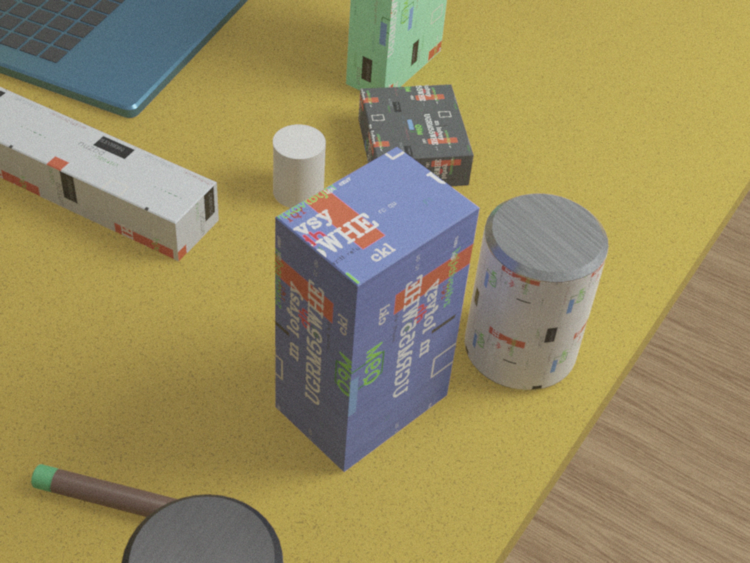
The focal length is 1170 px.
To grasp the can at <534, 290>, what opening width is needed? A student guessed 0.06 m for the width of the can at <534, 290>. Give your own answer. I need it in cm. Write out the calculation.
Depth ~ 71.1 cm
Edges: (475, 274), (590, 308)
Size in pixels = sqrt((590 - 475)**2 + (308 - 274)**2) = 120 px
Actual size = depth * size in pixels / focal length = 71.1 * 120 / 1170 = 7.3 cm
